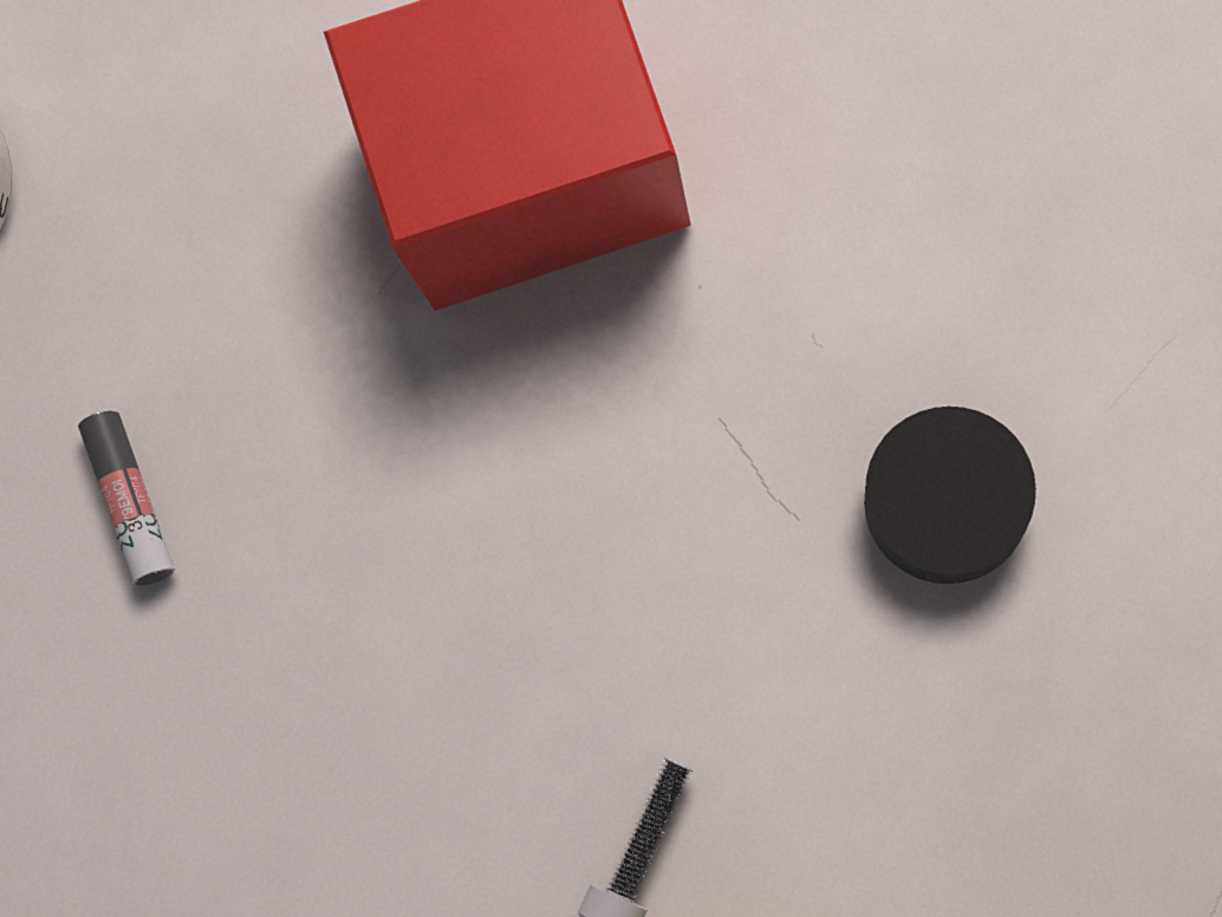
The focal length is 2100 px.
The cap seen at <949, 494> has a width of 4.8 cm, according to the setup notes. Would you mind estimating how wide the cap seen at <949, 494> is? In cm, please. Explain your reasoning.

Actual size ≈ 4.8 cm, as given
There's nothing to calculate: the width is 4.8 cm.
